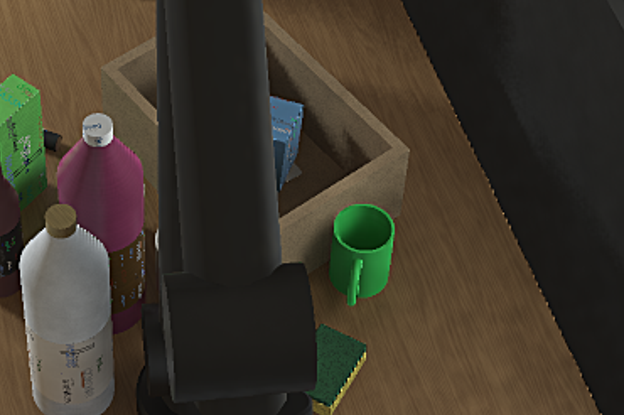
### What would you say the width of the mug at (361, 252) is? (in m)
0.06

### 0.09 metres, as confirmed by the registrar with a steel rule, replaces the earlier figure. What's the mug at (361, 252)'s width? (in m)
0.09

